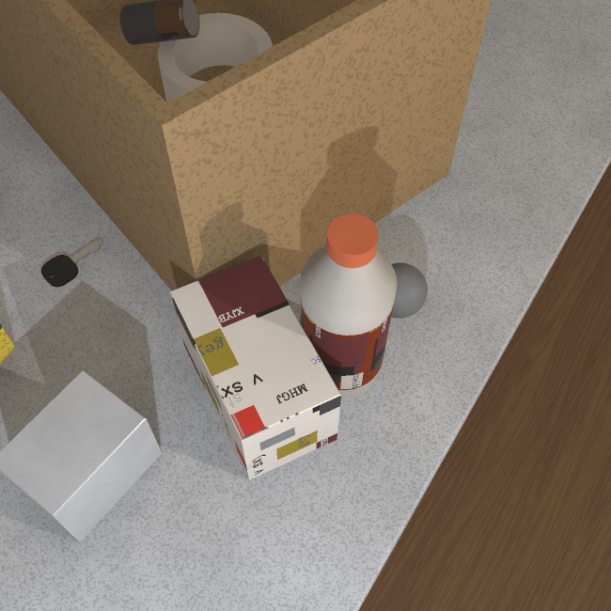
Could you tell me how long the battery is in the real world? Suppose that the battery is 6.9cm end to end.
6.9cm
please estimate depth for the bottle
47cm
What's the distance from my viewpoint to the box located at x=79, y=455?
48.7cm
